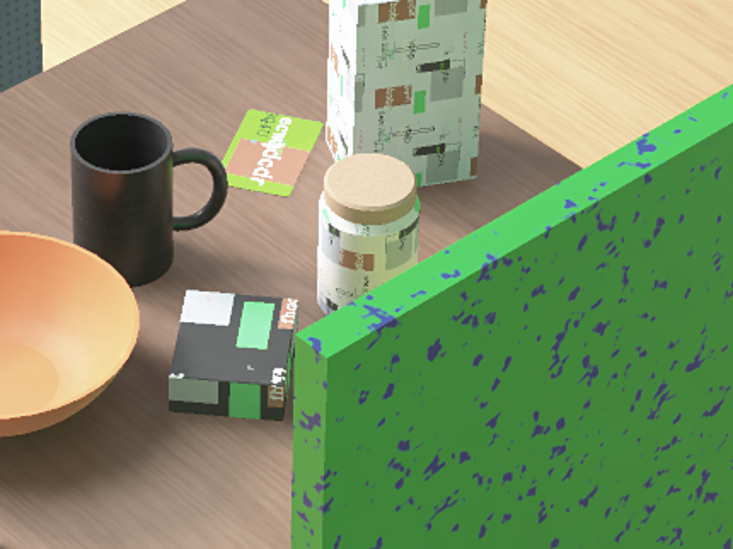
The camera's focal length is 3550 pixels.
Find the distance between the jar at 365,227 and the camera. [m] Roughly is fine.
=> 2.2 meters
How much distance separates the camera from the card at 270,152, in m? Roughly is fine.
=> 2.4 meters
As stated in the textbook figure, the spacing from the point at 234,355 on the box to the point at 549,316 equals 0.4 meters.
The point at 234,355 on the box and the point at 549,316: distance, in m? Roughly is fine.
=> 0.4 meters
